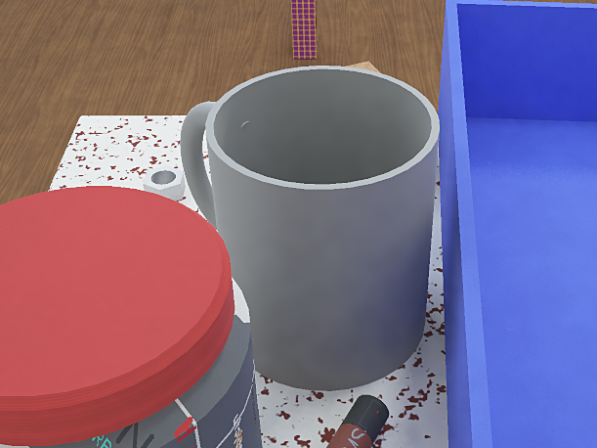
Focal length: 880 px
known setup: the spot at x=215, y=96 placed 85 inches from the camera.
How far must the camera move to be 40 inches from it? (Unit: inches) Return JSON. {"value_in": 45}
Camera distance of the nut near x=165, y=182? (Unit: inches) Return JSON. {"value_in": 22.9}
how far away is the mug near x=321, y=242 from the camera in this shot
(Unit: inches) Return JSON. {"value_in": 15}
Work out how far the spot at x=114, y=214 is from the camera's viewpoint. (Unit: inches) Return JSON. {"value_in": 10.7}
